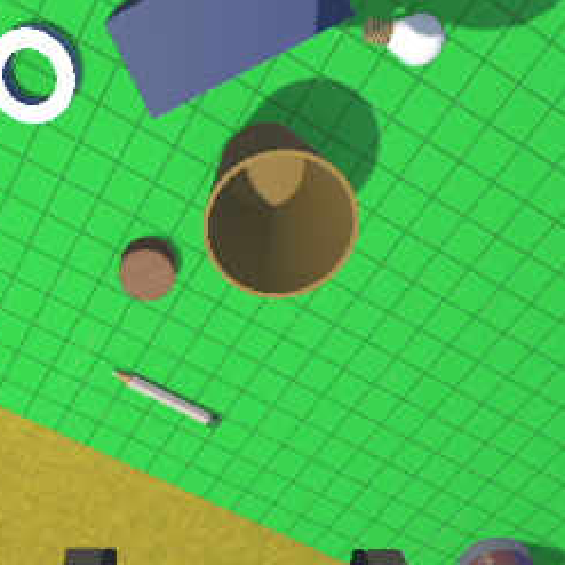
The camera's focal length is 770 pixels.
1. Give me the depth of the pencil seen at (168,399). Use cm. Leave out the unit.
55.8
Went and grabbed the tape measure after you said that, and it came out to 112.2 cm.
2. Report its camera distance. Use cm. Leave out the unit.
112.2
